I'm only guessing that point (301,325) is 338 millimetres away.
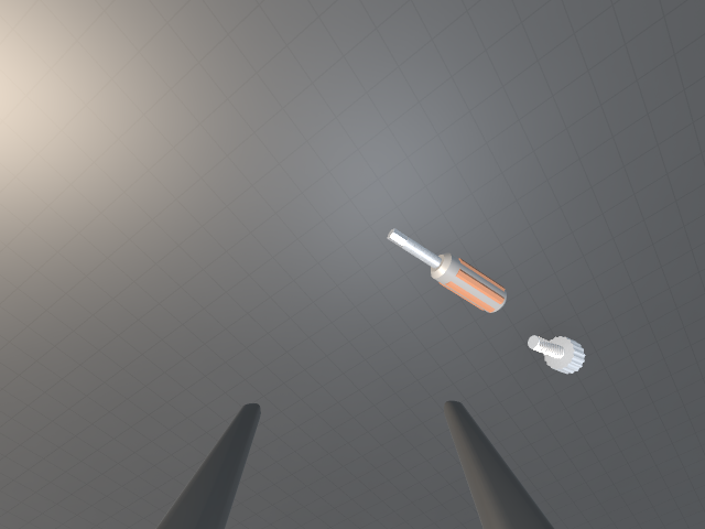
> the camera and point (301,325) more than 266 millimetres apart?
No.
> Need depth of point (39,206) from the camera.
Around 186 millimetres.
